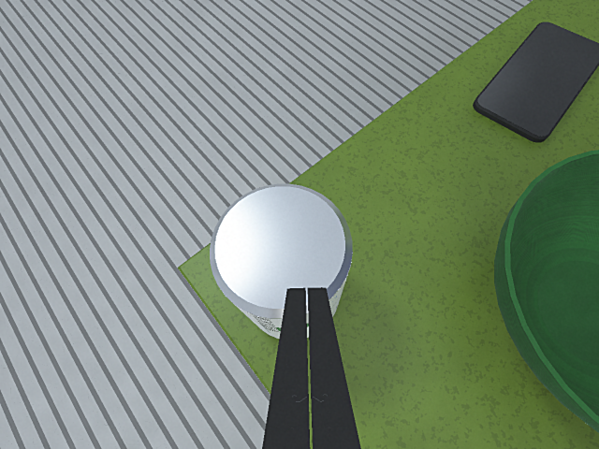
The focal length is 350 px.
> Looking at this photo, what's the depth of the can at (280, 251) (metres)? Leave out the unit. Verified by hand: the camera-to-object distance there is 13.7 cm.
0.137
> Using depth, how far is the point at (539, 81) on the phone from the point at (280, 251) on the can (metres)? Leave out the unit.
0.266
